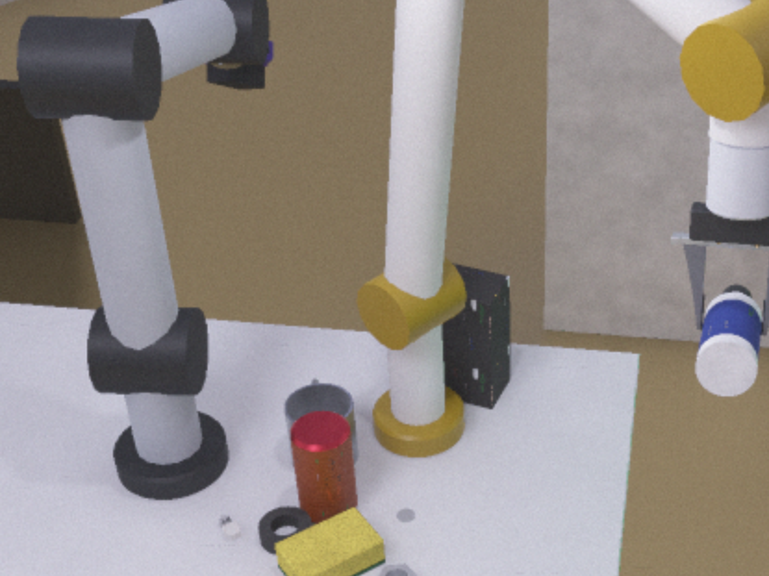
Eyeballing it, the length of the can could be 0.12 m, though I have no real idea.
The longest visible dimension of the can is 0.124 m.
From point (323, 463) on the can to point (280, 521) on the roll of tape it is 0.104 m.
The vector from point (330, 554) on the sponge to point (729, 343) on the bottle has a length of 0.551 m.
